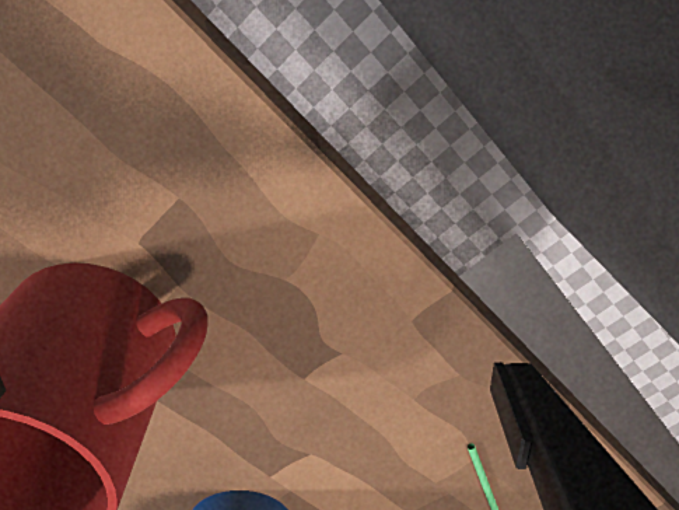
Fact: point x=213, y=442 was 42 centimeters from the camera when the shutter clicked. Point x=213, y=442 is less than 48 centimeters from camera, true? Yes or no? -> yes
